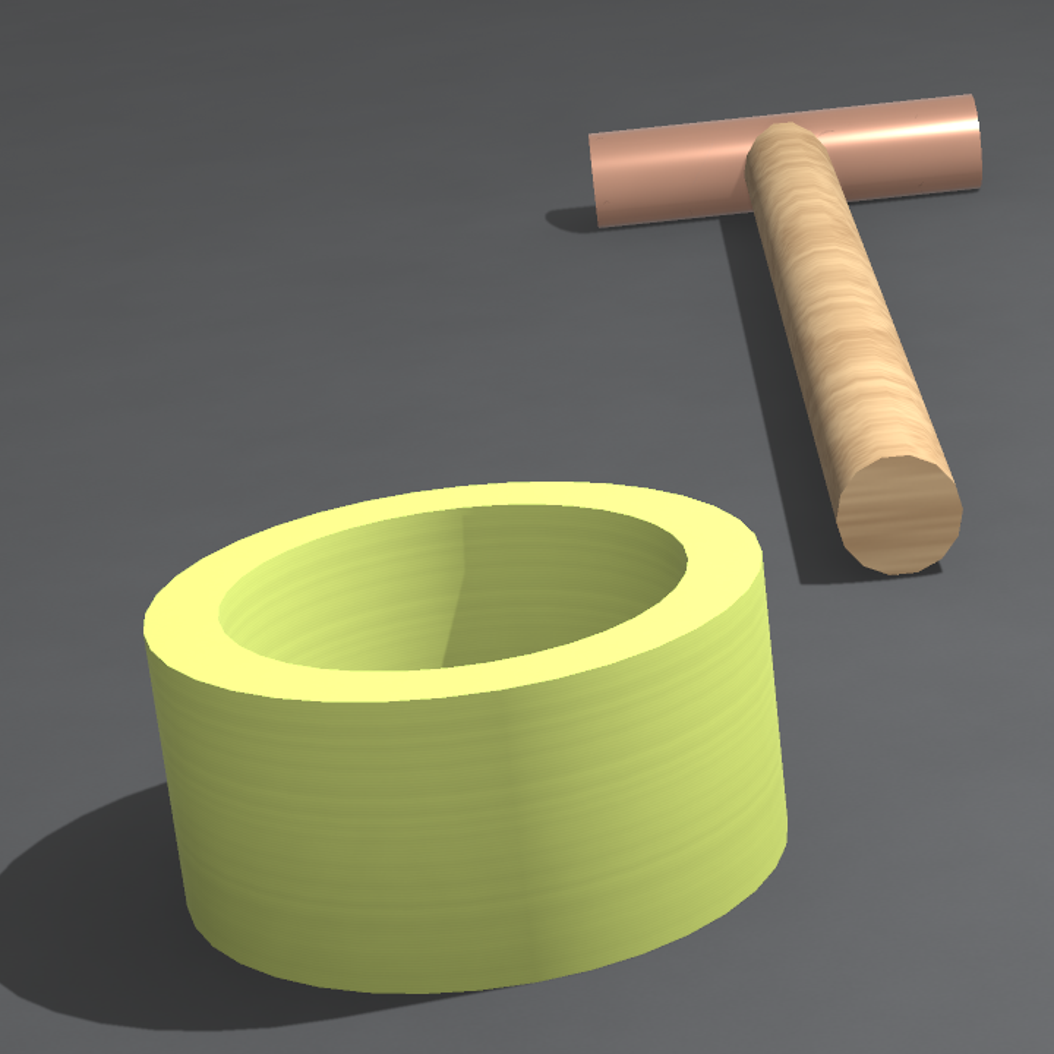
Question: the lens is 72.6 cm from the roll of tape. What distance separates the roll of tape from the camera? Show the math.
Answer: Depth ≈ 72.6 cm (from the question)
No estimate is needed, so the answer is 72.6 cm.
